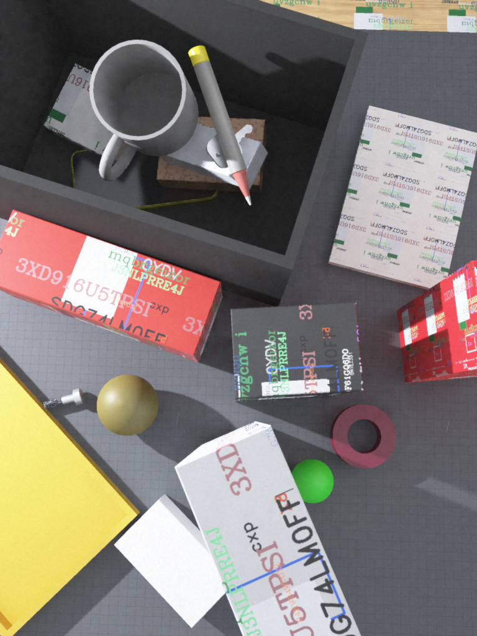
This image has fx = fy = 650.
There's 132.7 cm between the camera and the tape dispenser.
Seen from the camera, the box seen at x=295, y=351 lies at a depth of 48.1 cm.
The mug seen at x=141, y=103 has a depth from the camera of 59.3 cm.
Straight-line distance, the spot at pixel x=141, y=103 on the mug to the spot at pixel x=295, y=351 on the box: 27.9 cm.
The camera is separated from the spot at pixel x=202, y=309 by 57.6 cm.
